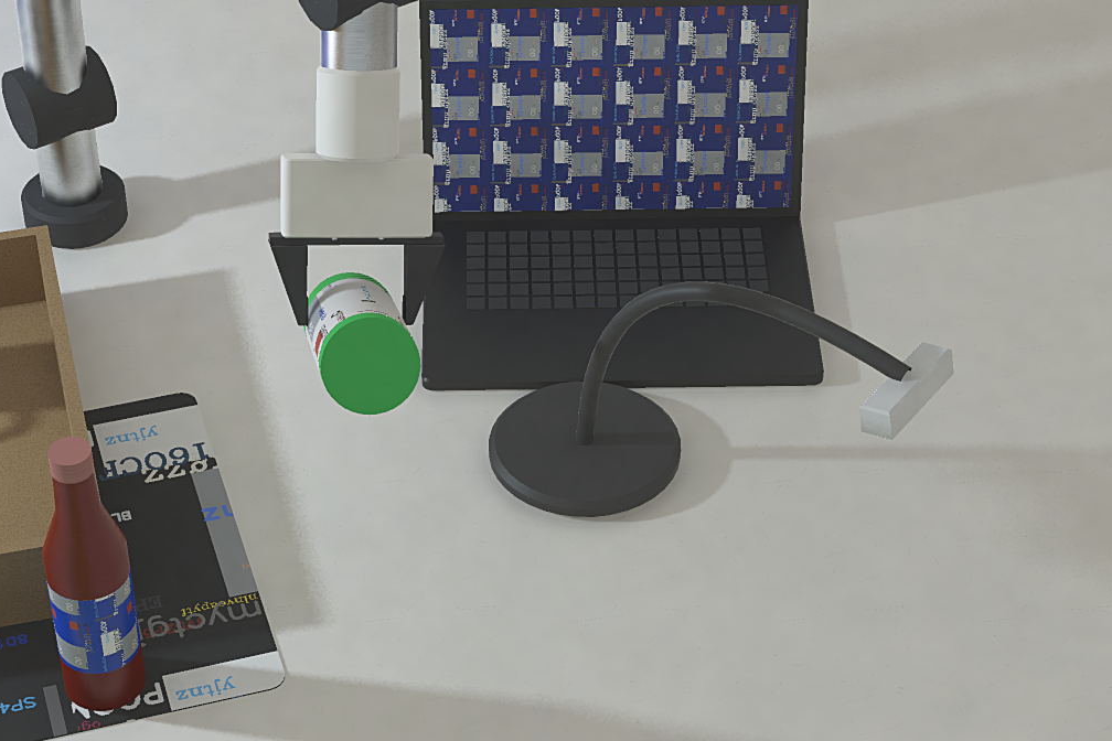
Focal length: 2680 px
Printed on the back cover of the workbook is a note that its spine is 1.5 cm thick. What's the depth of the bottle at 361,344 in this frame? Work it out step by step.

Physical span ~ 6.6 cm
Edges: (316, 361), (405, 325)
Span in pixels = sqrt((405 - 316)**2 + (361 - 325)**2) = 96 px
Distance = focal length * physical span / span in pixels = 2680 * 6.6 / 96 = 184.2 cm
